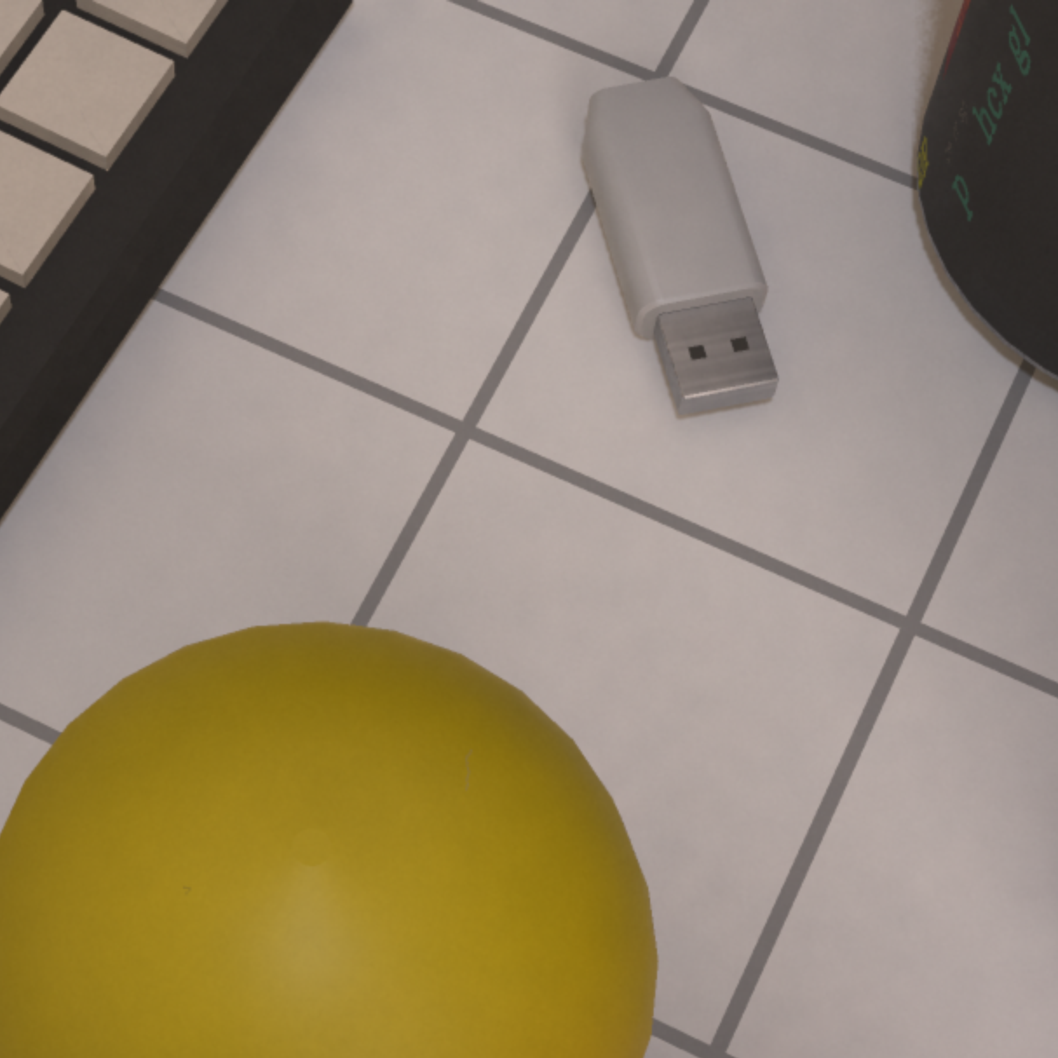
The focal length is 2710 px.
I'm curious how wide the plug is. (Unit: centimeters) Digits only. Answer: 1.7
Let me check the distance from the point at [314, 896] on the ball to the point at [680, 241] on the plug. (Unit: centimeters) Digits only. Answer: 12.6
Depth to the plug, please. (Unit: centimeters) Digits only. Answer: 33
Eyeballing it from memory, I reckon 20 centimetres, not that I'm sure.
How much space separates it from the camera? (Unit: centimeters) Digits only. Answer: 33
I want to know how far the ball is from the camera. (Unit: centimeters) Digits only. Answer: 23.4
